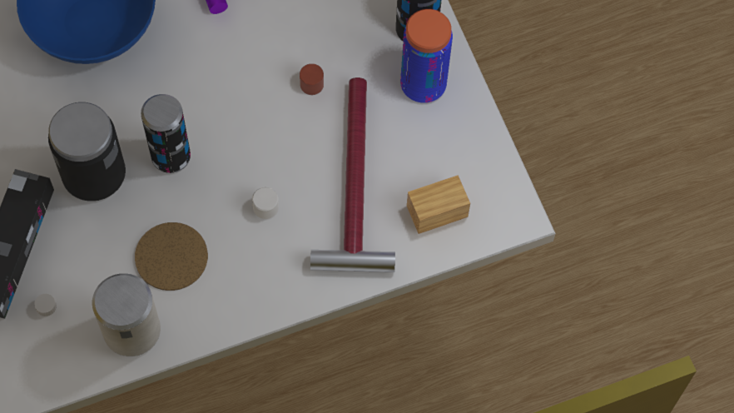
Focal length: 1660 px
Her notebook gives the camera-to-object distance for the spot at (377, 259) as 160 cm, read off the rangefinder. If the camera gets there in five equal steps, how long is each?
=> 32 cm
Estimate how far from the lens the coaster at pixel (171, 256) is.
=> 162 cm
